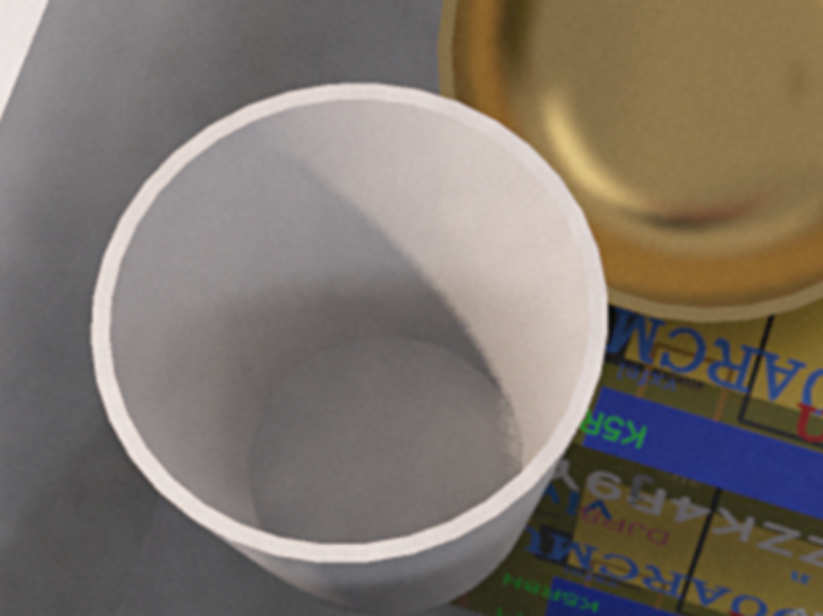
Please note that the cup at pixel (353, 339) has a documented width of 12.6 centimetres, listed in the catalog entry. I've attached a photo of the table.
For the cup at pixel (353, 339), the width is 12.6 centimetres.
